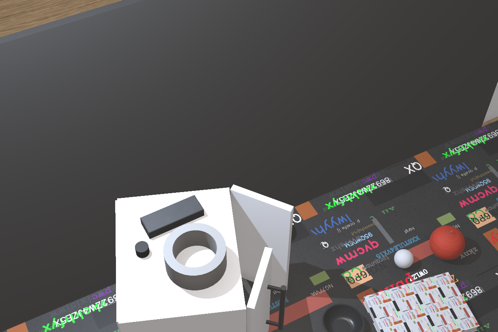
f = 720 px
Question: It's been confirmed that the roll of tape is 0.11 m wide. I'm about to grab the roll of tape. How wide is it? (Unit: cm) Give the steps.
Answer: Actual span = 11.0 cm, as given
Answer: 11.0 cm
